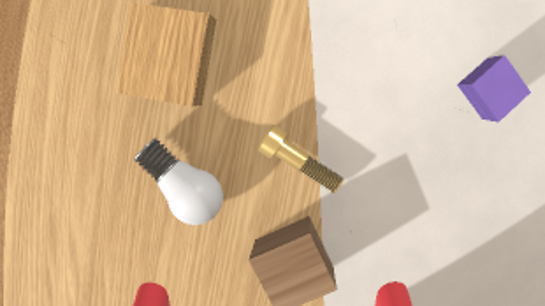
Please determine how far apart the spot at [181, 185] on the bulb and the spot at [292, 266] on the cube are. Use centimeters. 6.5 cm.
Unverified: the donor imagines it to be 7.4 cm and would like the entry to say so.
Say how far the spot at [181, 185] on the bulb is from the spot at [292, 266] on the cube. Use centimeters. 6.5 cm.
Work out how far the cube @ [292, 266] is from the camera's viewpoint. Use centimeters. 22.1 cm.
